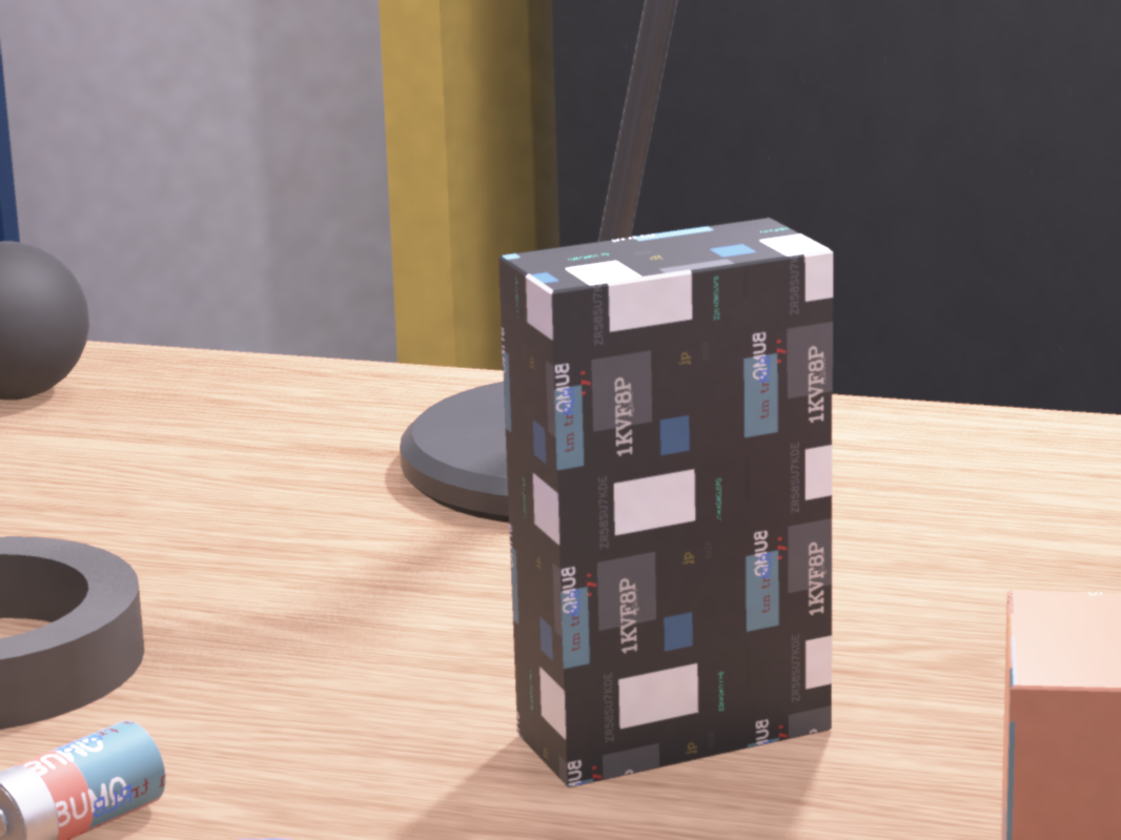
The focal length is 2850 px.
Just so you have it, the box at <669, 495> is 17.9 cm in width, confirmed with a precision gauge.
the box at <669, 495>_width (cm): 17.9
